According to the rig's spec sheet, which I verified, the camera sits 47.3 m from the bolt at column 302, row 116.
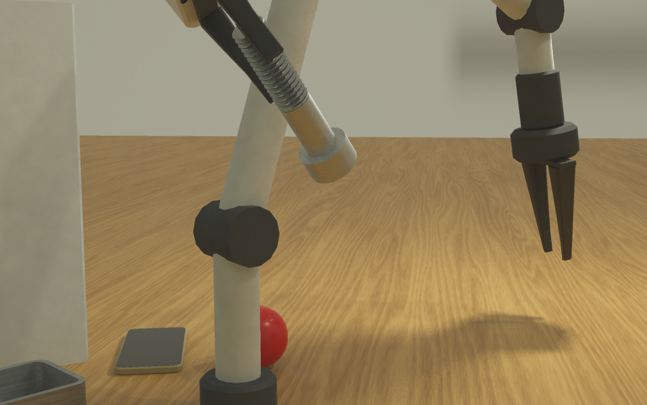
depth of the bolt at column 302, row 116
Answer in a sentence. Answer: That 47.3 m doesn't fit this picture. I'd estimate 47.3 cm.
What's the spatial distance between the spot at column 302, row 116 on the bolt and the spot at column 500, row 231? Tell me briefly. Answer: Somewhere around 129.5 cm.
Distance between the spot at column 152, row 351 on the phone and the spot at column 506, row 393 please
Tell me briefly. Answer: 37.5 cm
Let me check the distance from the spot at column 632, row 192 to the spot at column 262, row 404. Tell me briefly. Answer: Looks like 188.4 cm.
